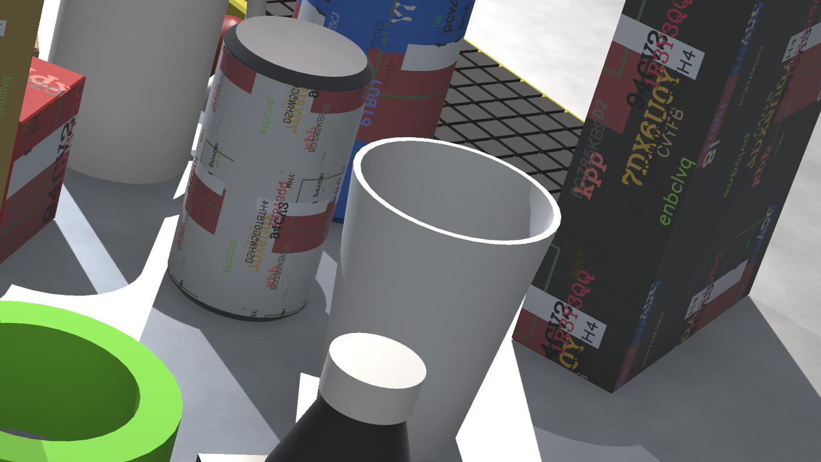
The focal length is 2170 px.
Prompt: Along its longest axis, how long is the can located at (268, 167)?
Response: 134 mm

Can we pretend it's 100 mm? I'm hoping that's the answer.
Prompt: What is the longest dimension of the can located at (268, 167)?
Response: 134 mm

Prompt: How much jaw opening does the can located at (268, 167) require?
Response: 65 mm

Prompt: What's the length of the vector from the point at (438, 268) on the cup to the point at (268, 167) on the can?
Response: 115 mm

